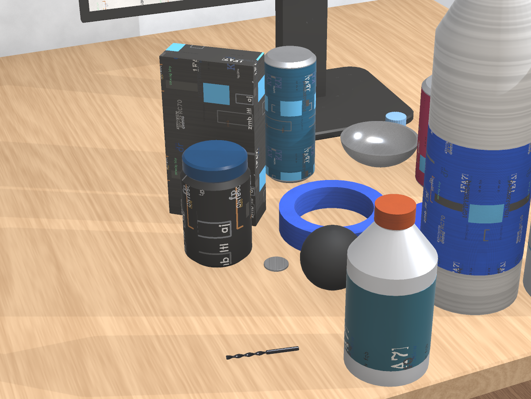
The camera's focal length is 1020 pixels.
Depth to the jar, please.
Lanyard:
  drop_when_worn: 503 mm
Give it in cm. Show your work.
Physical span ≈ 11.4 cm
Opposite edges: (214, 140), (217, 267)
Span in pixels = √((217 − 214)² + (267 − 140)²) = 127 px
Distance from the camera = focal length × physical span / span in pixels = 1020 × 11.4 / 127 = 91.6 cm
